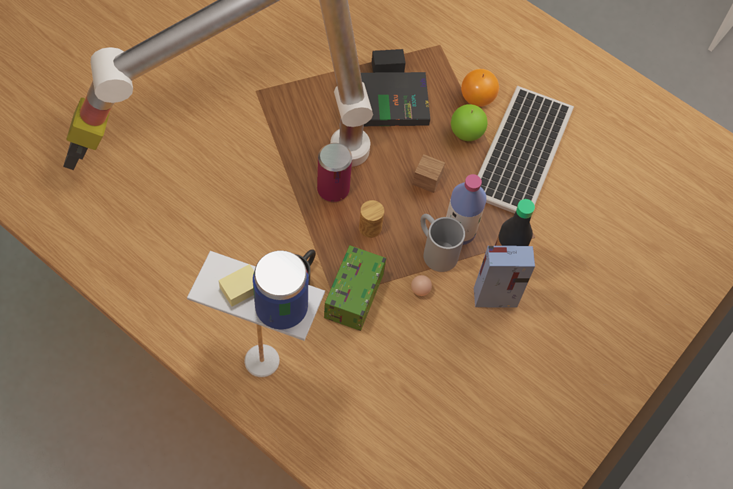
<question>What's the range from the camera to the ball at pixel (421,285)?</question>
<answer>~1.95 m</answer>
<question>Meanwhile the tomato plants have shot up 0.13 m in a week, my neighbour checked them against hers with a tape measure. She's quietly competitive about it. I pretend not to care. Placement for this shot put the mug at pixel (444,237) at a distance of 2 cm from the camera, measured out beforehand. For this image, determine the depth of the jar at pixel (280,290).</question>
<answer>~1.52 m</answer>
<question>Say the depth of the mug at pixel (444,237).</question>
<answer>2 cm can't be right. It looks like about 2.02 m.</answer>
